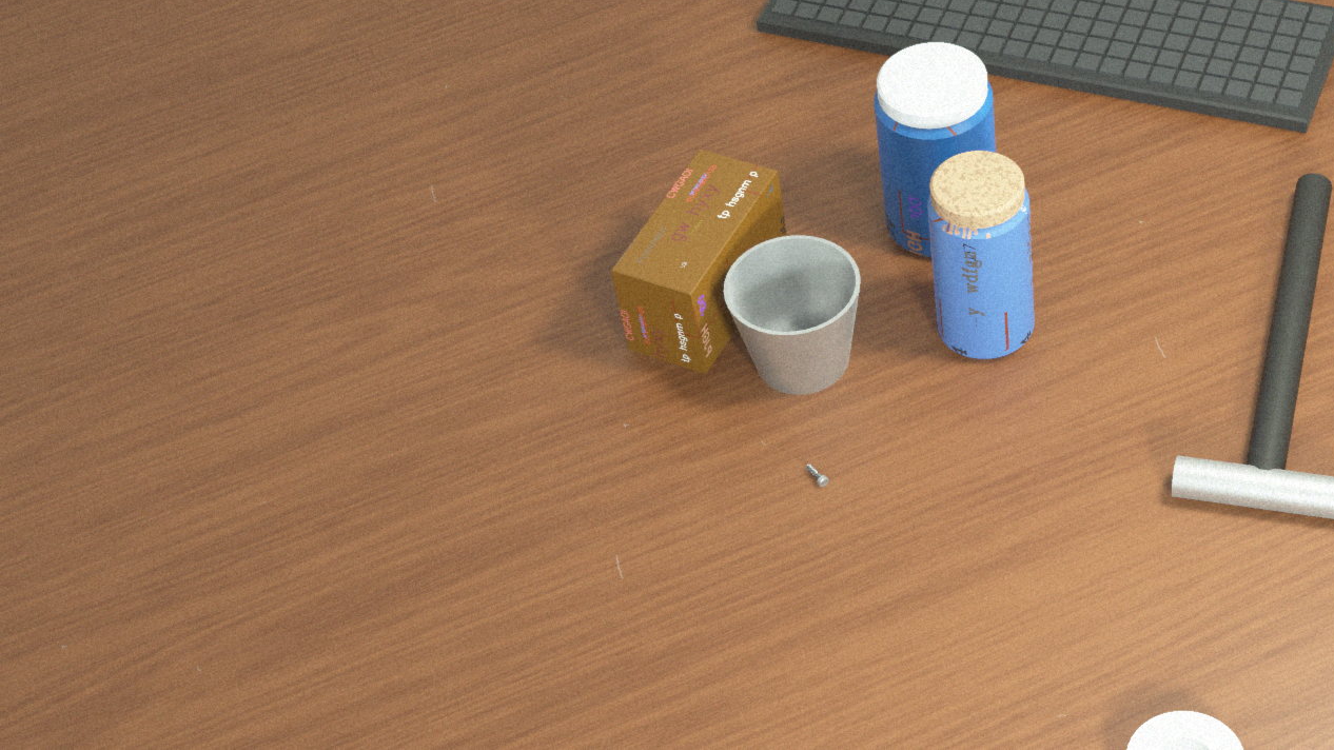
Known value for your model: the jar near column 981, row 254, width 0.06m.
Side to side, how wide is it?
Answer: 0.06m.
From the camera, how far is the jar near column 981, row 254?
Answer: Approximately 1.48m.
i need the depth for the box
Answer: Approximately 1.54m.
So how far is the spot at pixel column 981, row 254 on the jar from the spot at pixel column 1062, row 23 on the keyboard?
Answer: Approximately 0.32m.
